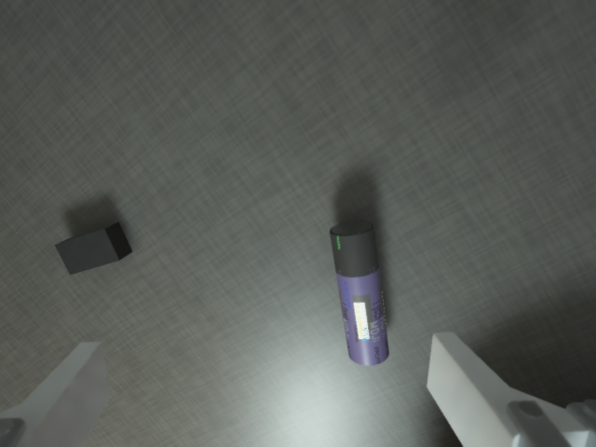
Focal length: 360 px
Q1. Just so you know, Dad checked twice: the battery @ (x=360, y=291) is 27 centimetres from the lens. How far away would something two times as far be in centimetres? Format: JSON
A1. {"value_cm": 54}

